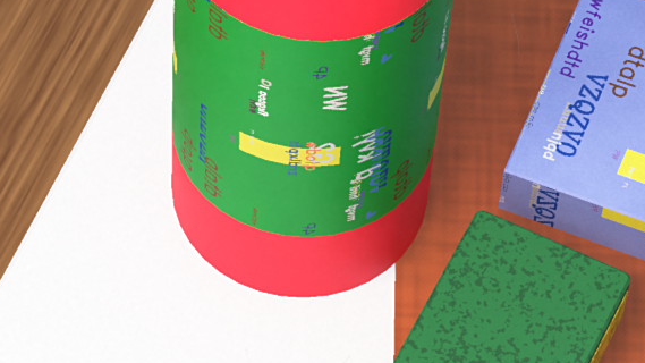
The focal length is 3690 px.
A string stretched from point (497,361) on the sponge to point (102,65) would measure 41 inches.
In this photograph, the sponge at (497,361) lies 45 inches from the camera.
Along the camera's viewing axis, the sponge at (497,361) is 45 inches out.
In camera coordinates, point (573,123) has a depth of 47 inches.
